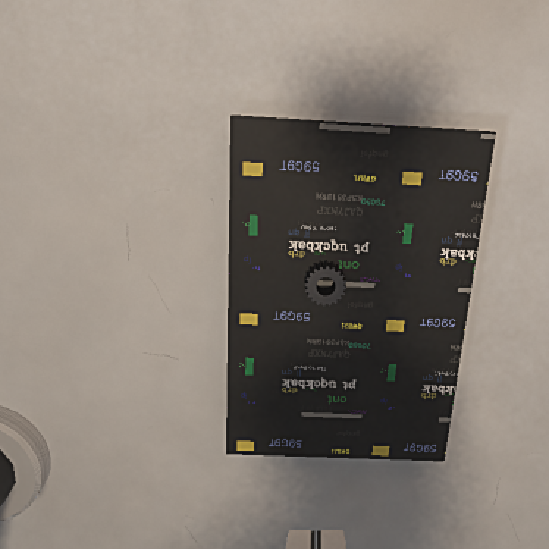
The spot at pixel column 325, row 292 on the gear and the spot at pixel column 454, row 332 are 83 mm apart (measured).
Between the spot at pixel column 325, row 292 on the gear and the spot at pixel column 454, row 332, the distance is 83 mm.
